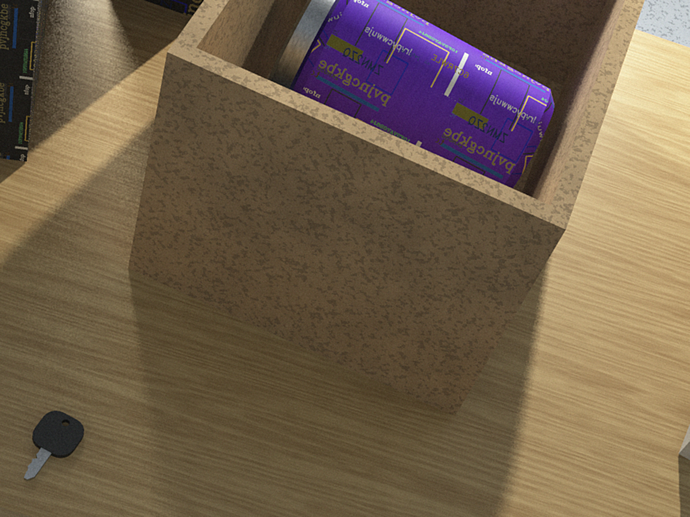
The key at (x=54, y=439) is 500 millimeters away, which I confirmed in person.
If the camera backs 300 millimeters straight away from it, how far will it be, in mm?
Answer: 800 millimeters
